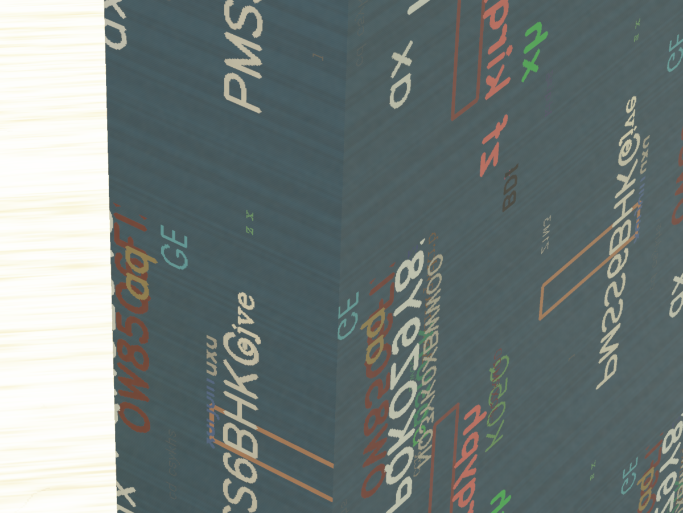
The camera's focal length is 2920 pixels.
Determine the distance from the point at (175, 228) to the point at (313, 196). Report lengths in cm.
3.6
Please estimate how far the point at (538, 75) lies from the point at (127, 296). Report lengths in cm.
8.5
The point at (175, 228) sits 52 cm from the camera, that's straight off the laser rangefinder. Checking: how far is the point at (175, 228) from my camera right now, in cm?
52
